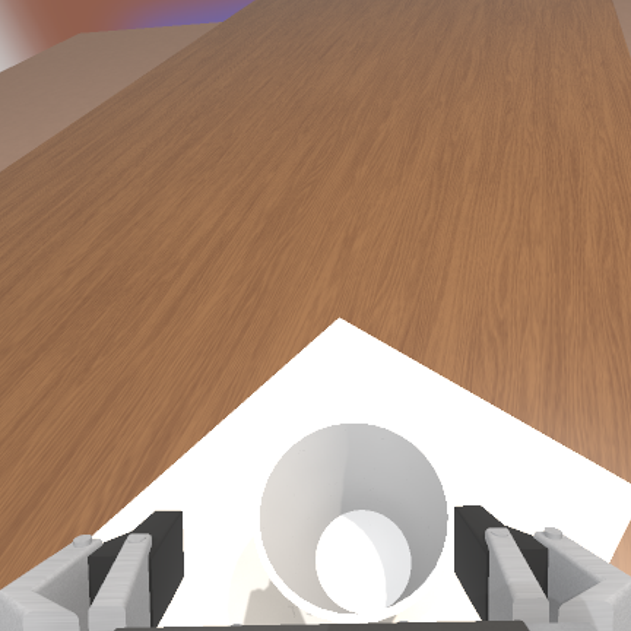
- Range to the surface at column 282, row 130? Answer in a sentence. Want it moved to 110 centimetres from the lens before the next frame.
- The surface at column 282, row 130 has a depth from the camera of 69.3 centimetres.
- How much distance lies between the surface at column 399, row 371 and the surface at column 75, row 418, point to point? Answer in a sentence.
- From the surface at column 399, row 371 to the surface at column 75, row 418 it is 26.8 centimetres.
